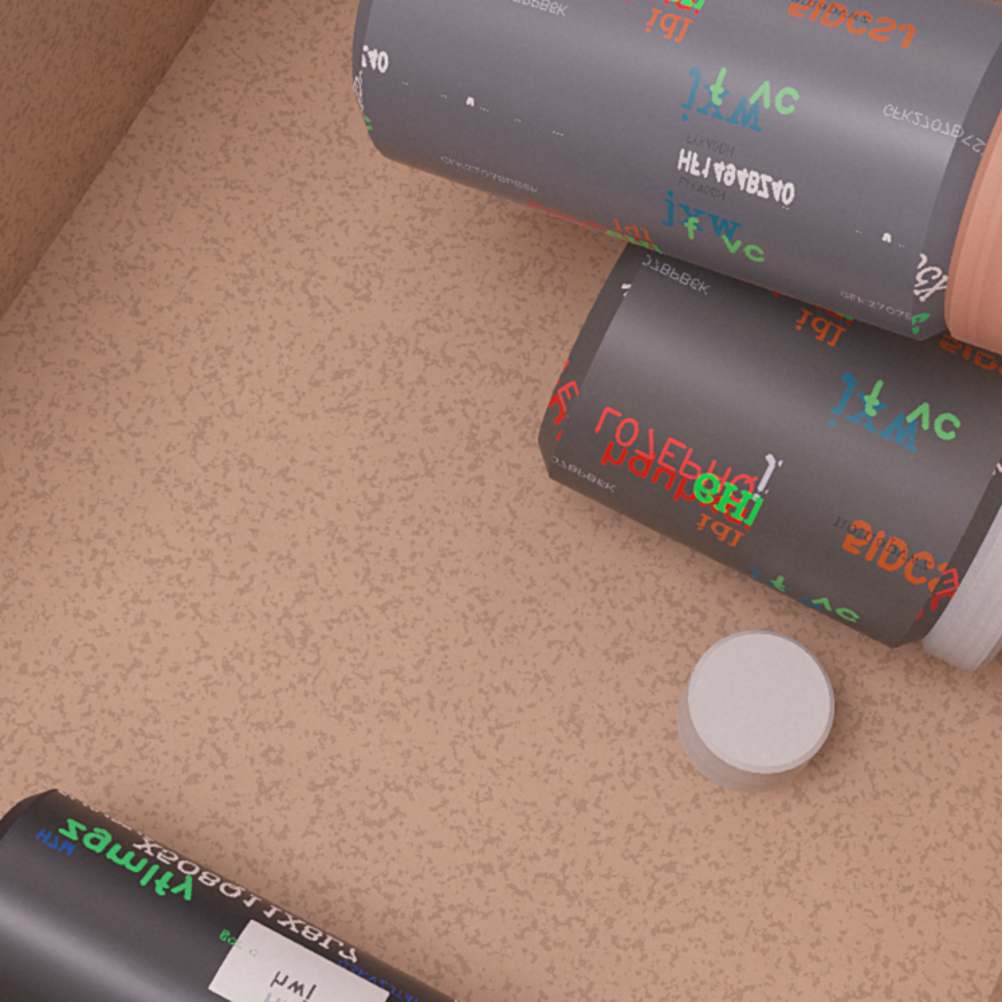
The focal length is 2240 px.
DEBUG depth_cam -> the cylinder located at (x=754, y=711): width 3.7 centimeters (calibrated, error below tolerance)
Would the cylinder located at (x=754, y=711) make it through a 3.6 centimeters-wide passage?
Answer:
No
